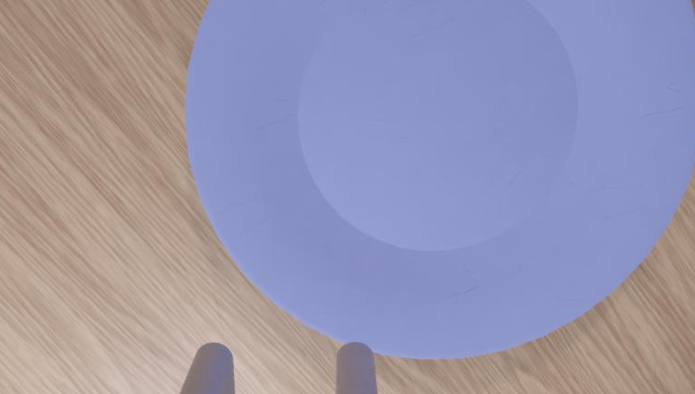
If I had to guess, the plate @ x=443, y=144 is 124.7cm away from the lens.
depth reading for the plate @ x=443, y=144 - 31.4cm.
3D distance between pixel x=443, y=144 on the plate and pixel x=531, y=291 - 8.2cm.
